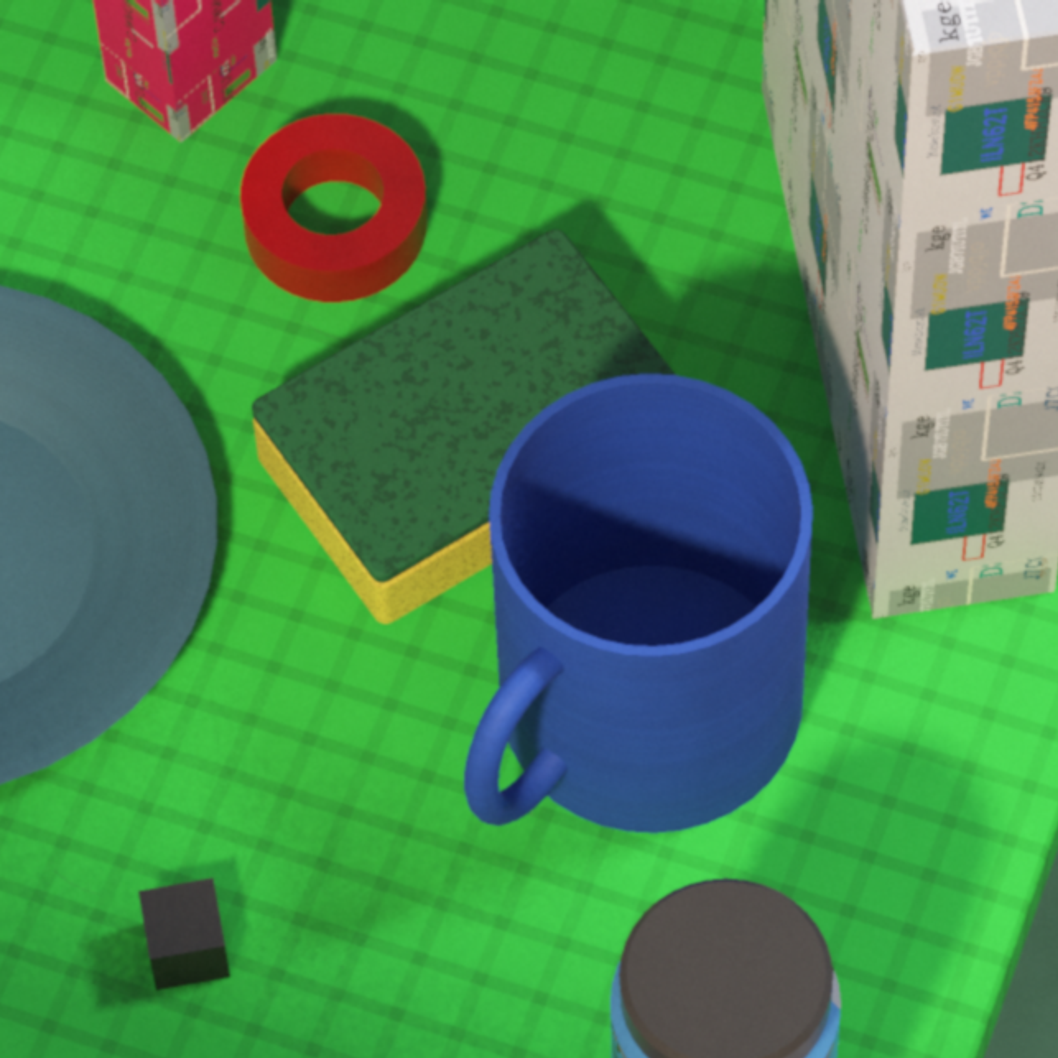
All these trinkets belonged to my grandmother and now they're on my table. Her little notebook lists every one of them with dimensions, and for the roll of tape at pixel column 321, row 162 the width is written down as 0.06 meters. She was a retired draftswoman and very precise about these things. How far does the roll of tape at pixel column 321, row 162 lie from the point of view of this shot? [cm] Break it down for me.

Physical size ~ 6.0 cm (from the question)
Edges: (244, 219), (425, 197)
Size in pixels = sqrt((425 - 244)**2 + (219 - 197)**2) = 182 px
Focal length ~ 5530 px
Depth = focal length * physical size / size in pixels = 5530 * 6.0 / 182 = 182.3 cm
